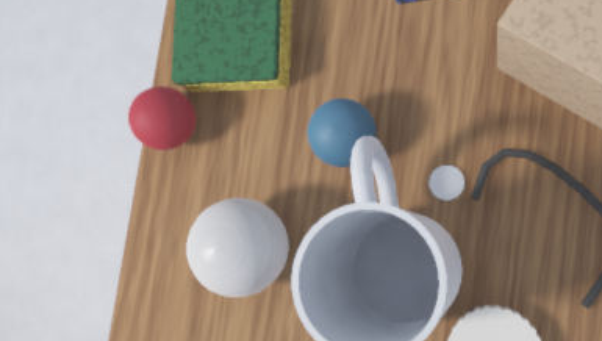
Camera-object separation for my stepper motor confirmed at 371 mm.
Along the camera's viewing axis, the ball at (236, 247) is 308 mm out.
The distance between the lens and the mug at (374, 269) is 332 mm.
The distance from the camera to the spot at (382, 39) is 351 mm.
